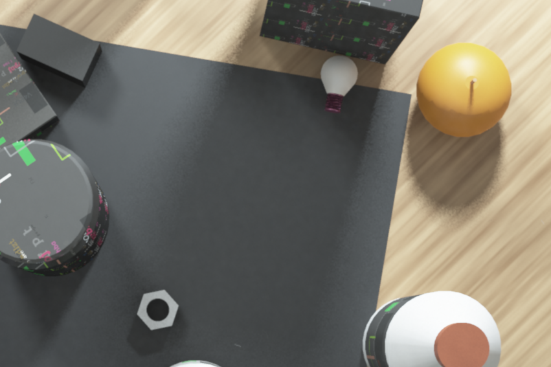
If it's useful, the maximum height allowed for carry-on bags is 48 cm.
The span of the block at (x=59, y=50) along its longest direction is 5.4 cm.
